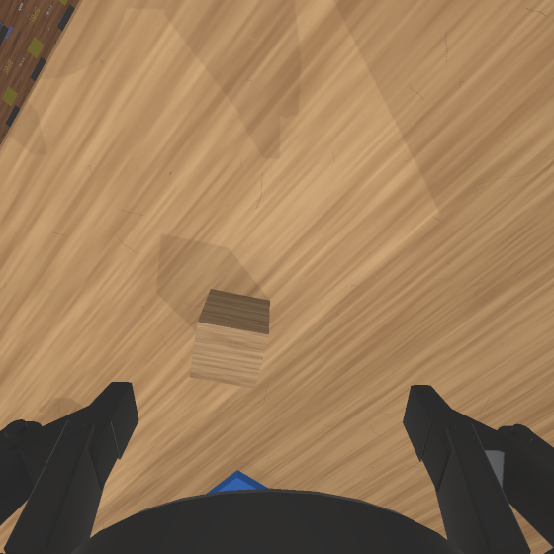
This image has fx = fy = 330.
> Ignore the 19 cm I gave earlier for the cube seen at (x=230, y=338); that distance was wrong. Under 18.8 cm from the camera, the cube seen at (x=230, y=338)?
yes
